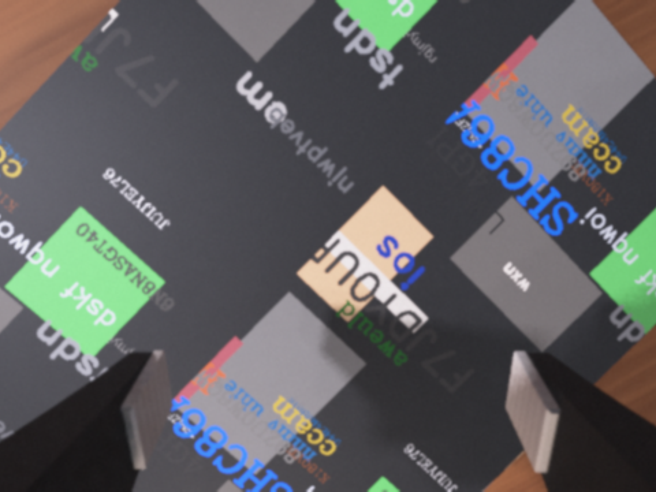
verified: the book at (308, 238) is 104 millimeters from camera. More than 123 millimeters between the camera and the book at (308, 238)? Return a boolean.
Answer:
false
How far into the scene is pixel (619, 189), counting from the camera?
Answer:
108 millimeters
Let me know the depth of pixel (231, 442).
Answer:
109 millimeters
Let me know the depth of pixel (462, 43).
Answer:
101 millimeters
